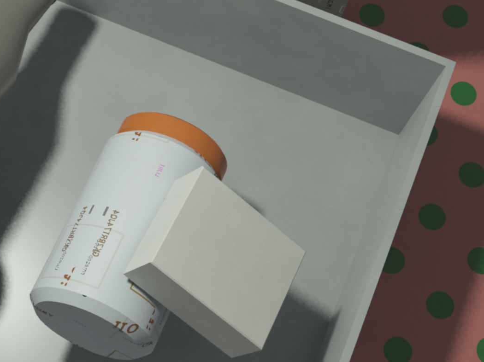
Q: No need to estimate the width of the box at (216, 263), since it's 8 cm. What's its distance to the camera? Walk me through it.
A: Real size = 8.0 cm, as given
Edge pixels: (156, 214), (279, 310)
Apparent size = √((279 - 156)² + (310 - 214)²) = 156 px
Focal length ≈ 1080 px
Distance from the camera = focal length × real size / apparent size = 1080 × 8.0 / 156 = 55.4 cm
